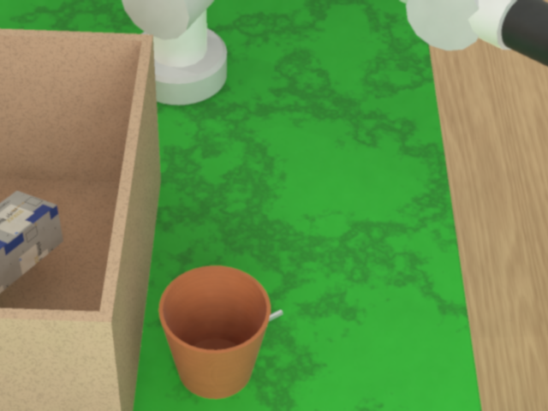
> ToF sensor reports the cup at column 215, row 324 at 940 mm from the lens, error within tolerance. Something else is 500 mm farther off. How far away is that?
1440 mm
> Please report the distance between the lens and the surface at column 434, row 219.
Approximately 1057 mm
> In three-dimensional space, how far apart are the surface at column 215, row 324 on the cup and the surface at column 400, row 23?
Approximately 472 mm
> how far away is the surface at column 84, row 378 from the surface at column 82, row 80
Approximately 296 mm
